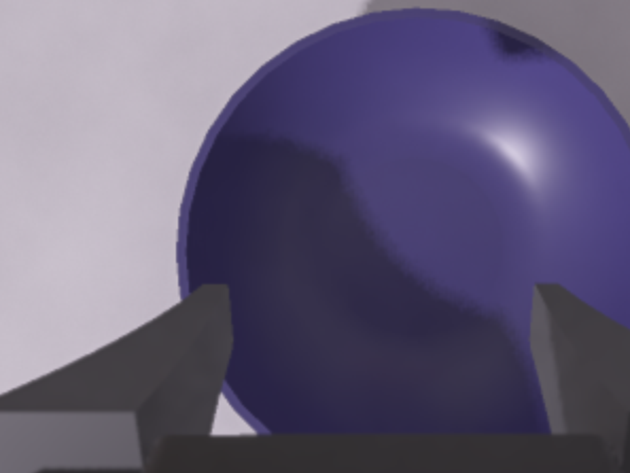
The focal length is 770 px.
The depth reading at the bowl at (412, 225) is 10.4 inches.
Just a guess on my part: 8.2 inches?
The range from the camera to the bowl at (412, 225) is 10.4 inches.
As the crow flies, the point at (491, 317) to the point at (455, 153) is 2.3 inches.
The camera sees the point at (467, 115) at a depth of 10 inches.
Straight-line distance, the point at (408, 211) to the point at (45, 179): 5 inches.
